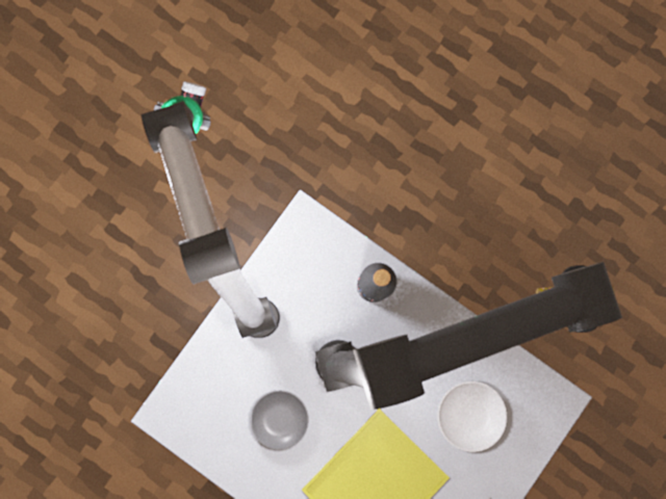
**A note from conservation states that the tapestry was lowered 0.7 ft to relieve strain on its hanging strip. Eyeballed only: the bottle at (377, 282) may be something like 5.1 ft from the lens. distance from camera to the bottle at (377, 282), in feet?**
4.7

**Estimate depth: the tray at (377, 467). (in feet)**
5.6

